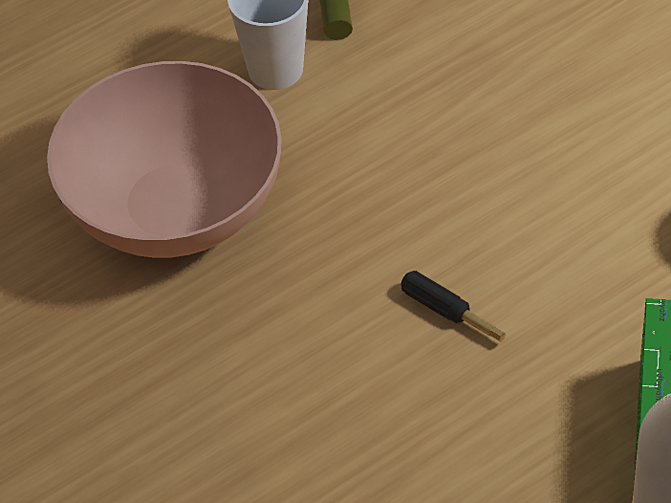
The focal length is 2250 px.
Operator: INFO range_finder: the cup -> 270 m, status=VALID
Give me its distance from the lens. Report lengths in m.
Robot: About 1.85 m, going by the photo. Is 270 m a typo?
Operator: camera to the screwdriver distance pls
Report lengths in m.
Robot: 1.75 m
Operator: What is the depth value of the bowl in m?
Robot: 1.87 m
